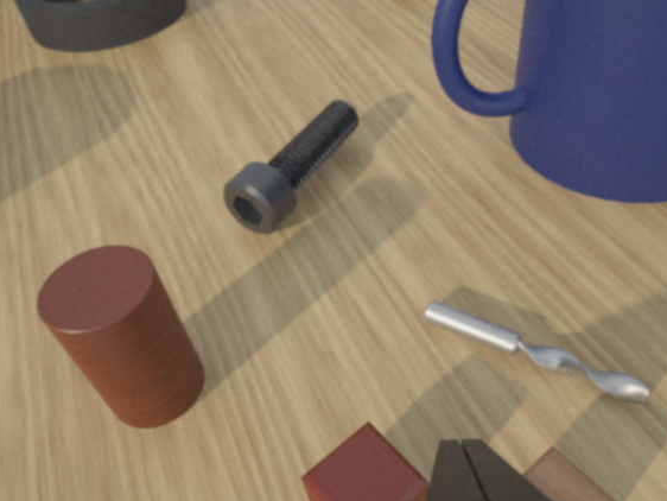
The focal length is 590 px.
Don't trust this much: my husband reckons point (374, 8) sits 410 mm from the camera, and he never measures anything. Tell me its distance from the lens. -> Roughly 356 mm
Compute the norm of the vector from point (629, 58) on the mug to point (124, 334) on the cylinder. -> Roughly 169 mm
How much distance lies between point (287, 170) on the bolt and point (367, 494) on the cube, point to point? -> Roughly 129 mm
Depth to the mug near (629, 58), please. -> Roughly 183 mm
